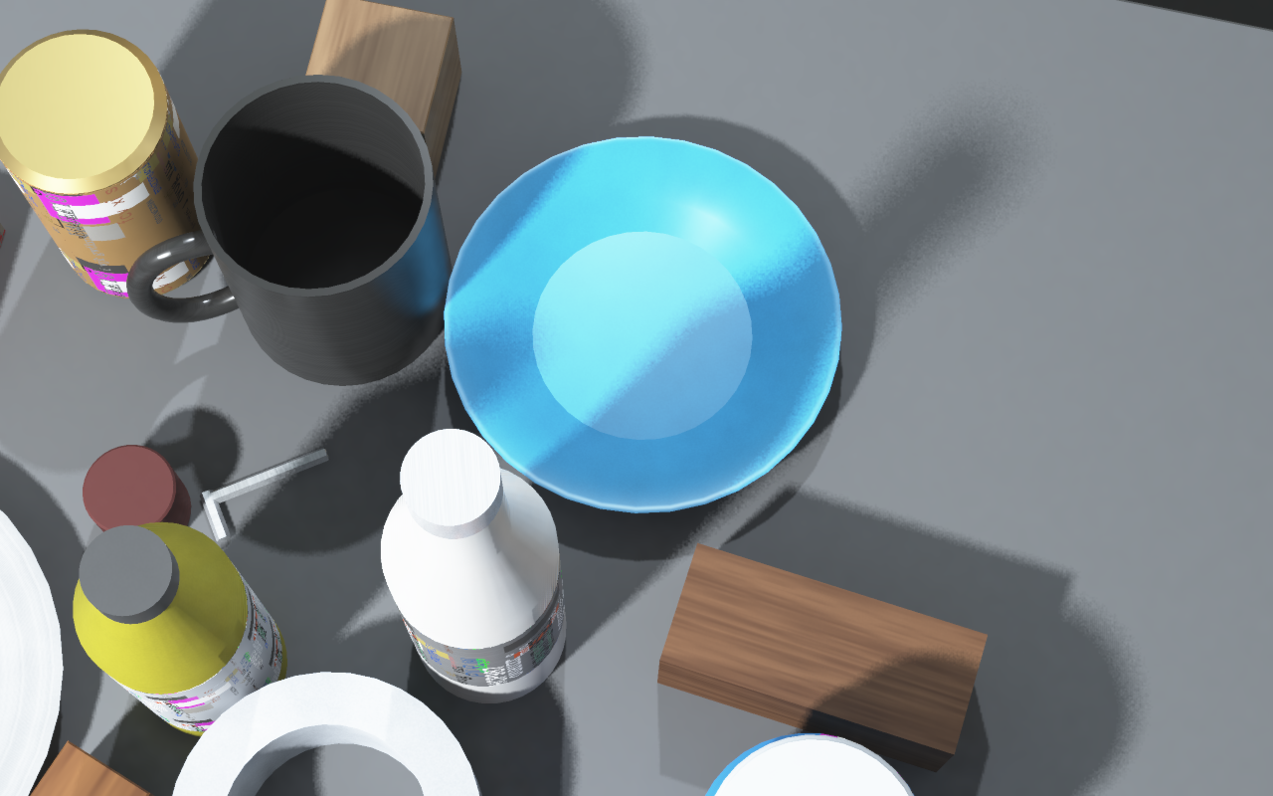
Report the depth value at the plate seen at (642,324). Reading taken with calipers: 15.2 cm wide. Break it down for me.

Real size ≈ 15.2 cm (your figure)
Edges: (445, 301), (838, 348)
Size in the image = √((838 − 445)² + (348 − 301)²) = 396 px
Focal length ≈ 2240 px
Distance = focal length × real size / size in the image = 2240 × 15.2 / 396 = 86.0 cm
